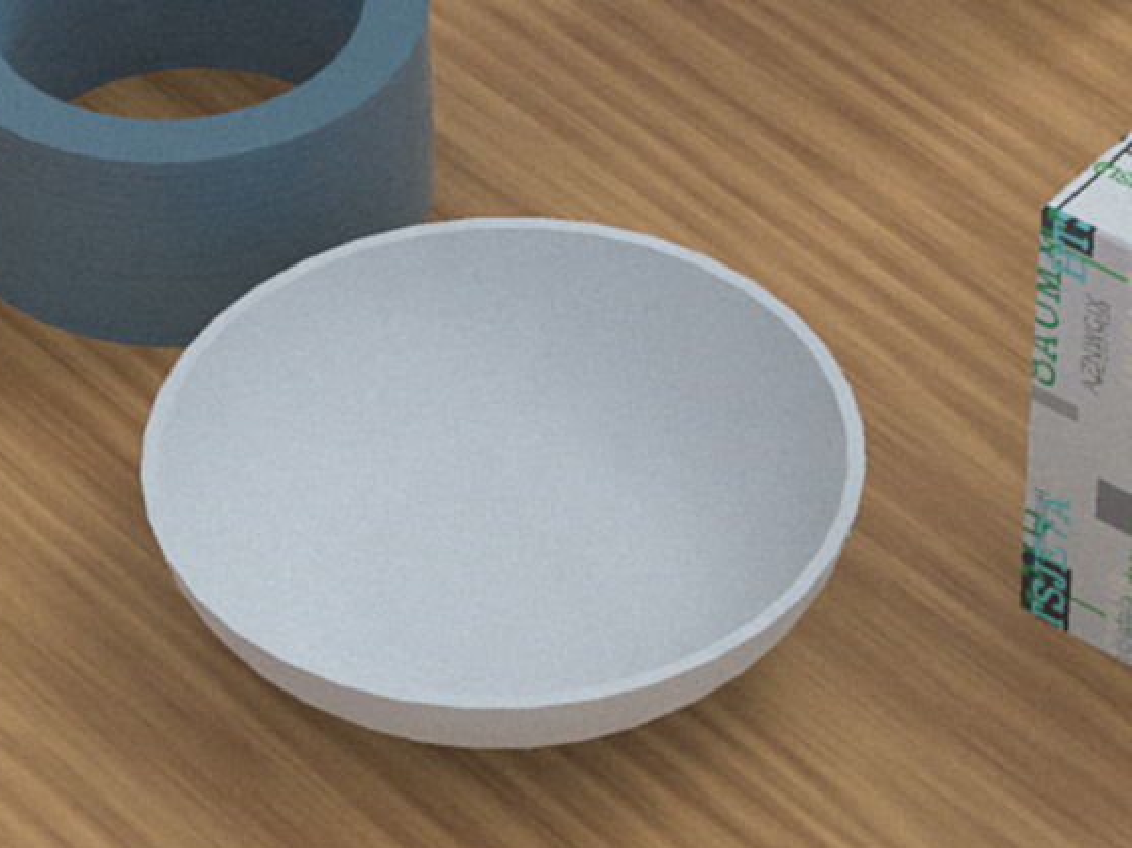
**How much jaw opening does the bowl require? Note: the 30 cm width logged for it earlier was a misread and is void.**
13.2 cm

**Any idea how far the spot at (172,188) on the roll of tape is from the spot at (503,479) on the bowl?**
8.6 cm

